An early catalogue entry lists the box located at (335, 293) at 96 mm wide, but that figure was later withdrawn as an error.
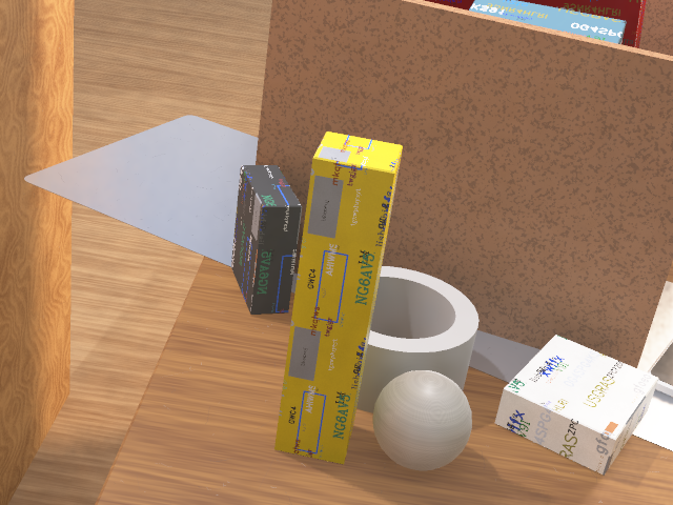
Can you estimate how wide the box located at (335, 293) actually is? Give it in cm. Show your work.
Depth ≈ 51.9 cm
Edges: (295, 290), (374, 304)
Size in the image = √((374 - 295)² + (304 - 290)²) = 80 px
Focal length ≈ 990 px
Real size = depth × size in the image / focal length = 51.9 × 80 / 990 = 4.2 cm
